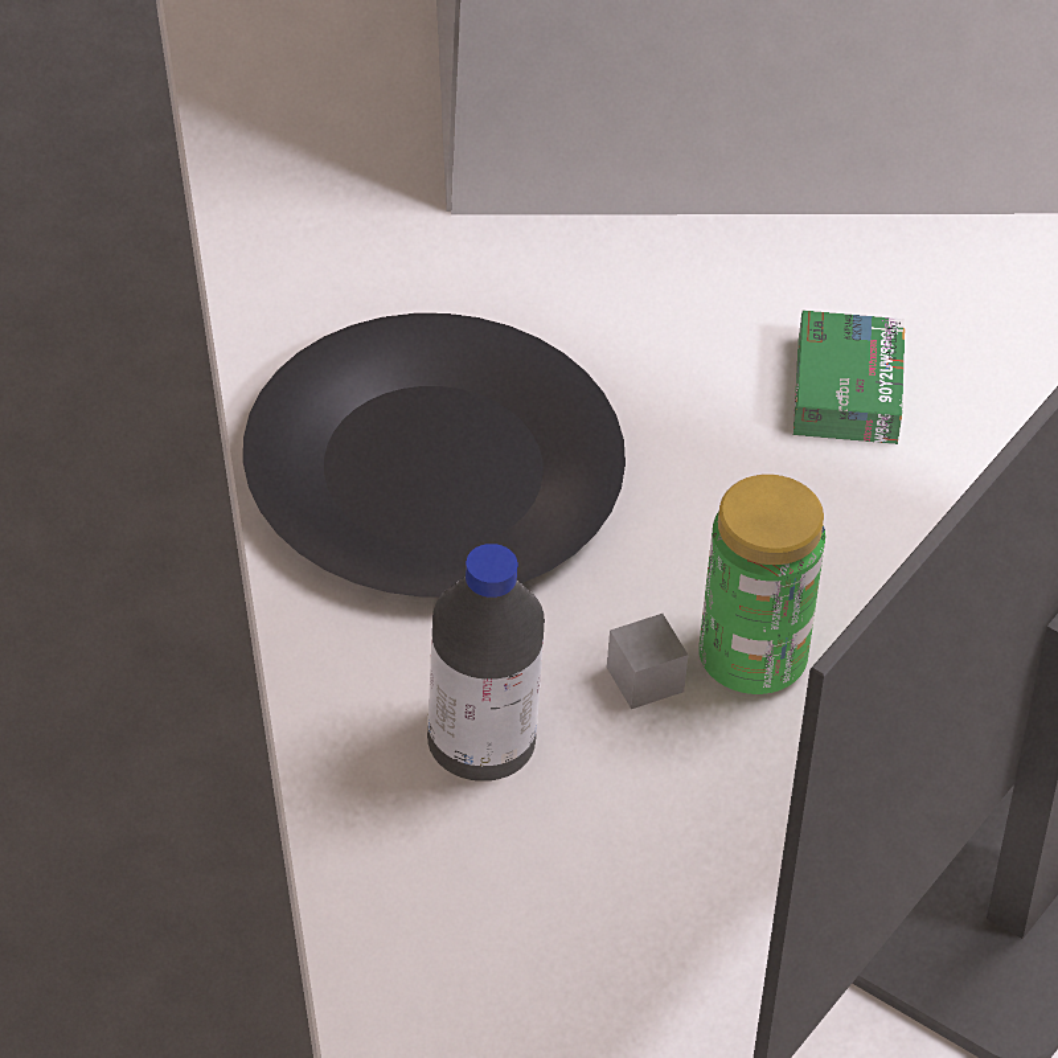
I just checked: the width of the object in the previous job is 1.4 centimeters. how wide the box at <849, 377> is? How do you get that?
Depth ≈ 288.9 cm
Opposite edges: (796, 372), (902, 381)
Size in the image = √((902 - 796)² + (381 - 372)²) = 106 px
Focal length ≈ 4450 px
Real size = depth · size in the image / focal length = 288.9 · 106 / 4450 = 6.9 cm
